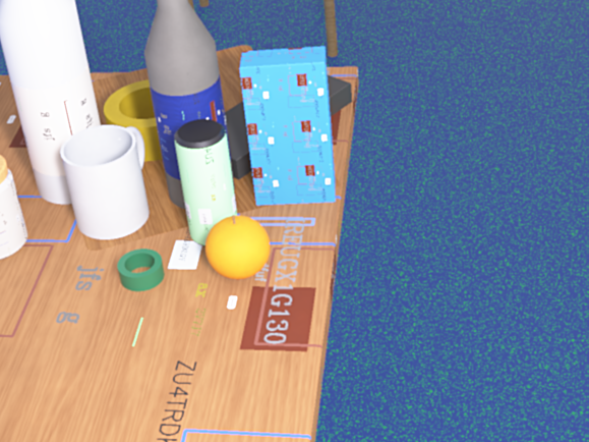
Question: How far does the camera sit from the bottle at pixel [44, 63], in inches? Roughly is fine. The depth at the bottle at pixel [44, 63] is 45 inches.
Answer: 45 inches.

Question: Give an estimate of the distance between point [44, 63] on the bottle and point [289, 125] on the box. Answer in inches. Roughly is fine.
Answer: 10 inches.

